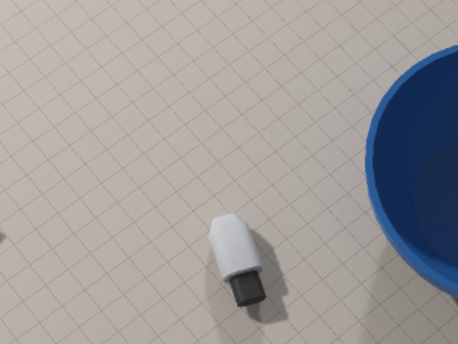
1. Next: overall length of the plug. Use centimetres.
Maybe 3.9 cm.
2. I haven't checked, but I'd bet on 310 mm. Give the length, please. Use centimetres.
It comes to about 3.9 cm.
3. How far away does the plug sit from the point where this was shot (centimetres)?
I'd estimate 44.8 cm.
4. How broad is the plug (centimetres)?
I'd put it at 1.7 cm.
